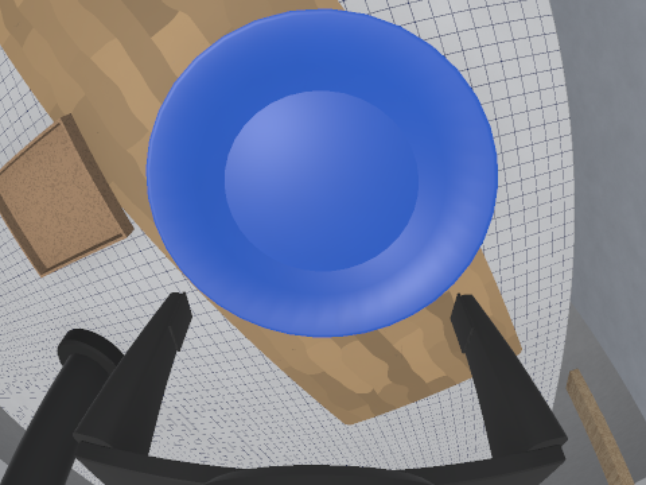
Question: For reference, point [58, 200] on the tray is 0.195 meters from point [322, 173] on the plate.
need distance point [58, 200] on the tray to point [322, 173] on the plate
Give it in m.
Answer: 0.195 meters

